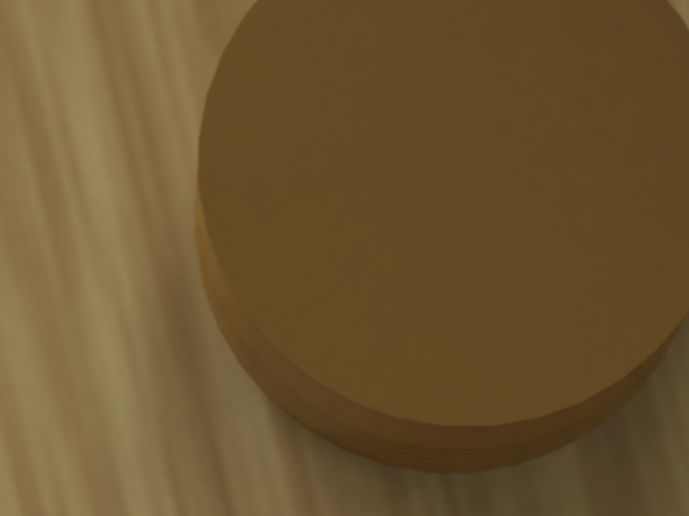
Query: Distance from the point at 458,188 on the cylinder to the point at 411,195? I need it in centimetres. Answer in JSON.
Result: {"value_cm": 0.4}
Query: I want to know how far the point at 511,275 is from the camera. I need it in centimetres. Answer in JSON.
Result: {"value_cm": 46.8}
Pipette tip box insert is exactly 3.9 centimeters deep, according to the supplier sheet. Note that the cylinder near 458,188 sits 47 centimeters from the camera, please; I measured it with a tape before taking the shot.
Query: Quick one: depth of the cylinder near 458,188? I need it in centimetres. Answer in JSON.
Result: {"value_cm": 47}
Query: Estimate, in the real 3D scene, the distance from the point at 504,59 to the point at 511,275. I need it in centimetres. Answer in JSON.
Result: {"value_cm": 2}
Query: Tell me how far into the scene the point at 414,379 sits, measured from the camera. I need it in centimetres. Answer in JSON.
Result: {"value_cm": 46.6}
